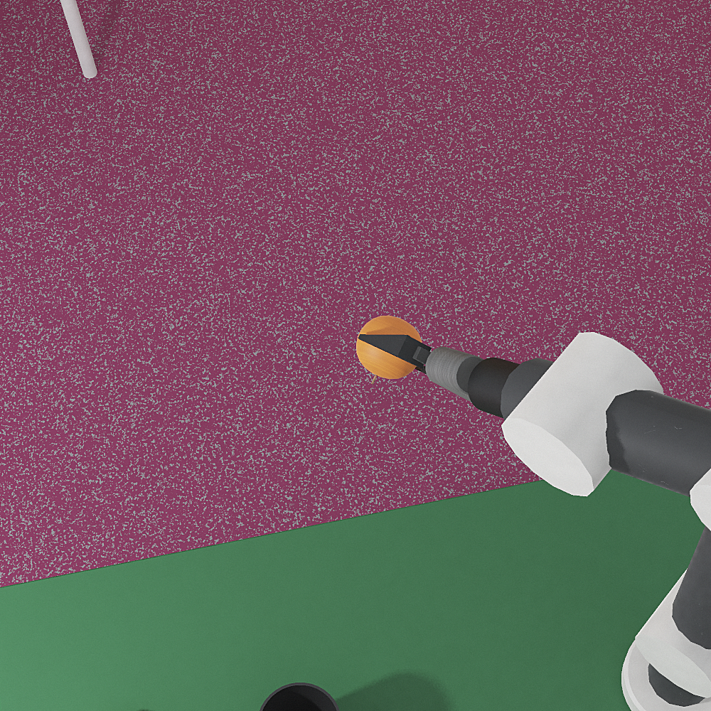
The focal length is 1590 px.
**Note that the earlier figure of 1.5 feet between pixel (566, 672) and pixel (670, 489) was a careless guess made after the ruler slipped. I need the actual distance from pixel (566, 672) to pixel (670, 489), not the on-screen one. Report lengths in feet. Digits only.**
1.8

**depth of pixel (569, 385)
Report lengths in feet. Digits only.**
4.2

